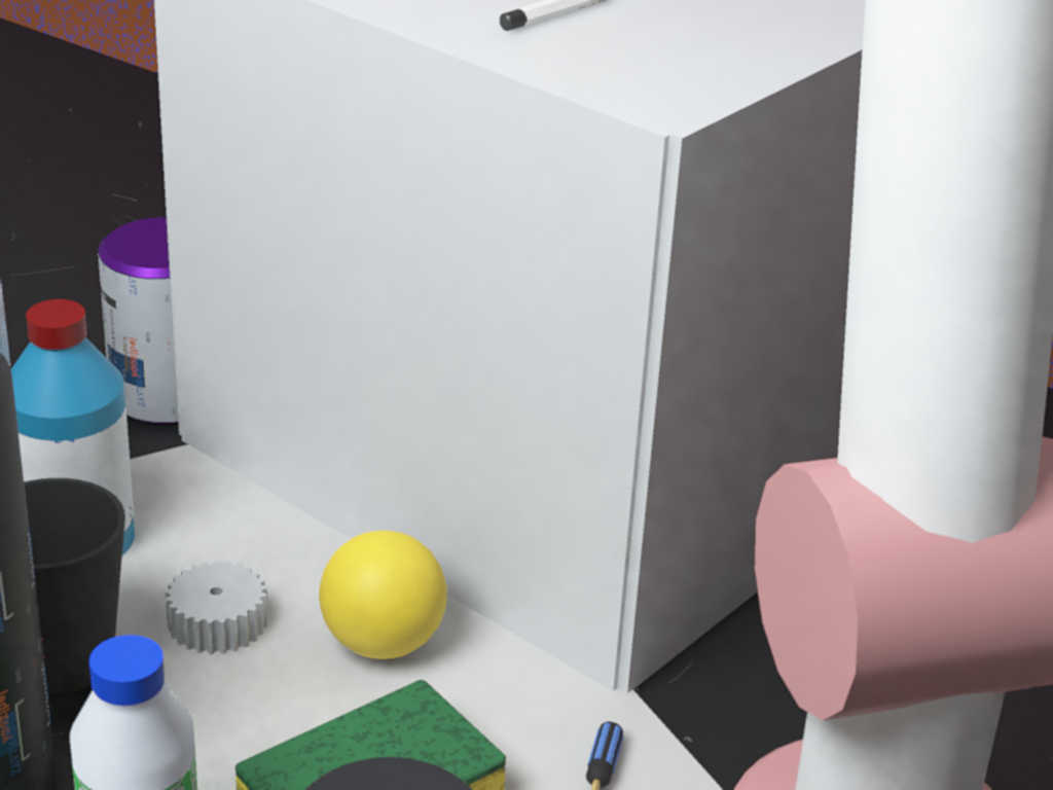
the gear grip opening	5.2cm
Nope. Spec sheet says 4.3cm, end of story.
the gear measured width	4.3cm
